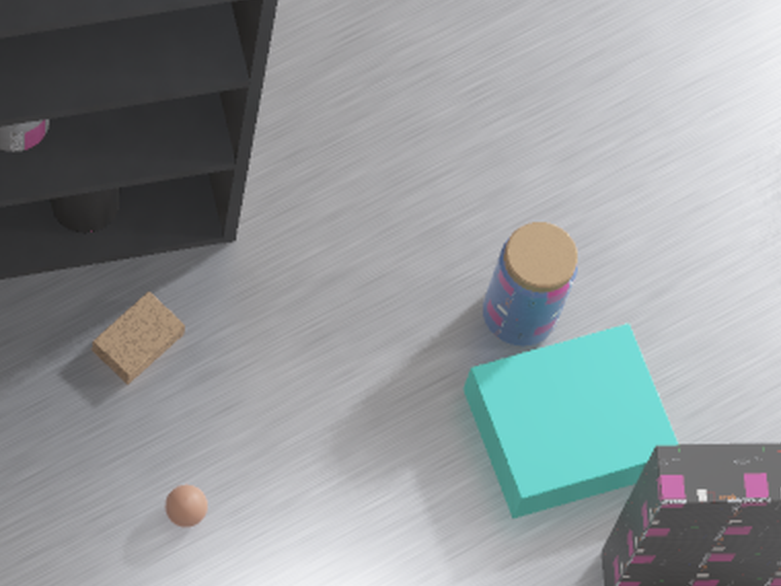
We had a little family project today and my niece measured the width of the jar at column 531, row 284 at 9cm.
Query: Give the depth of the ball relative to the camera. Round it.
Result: 408cm
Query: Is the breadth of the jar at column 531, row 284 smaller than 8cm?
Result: No
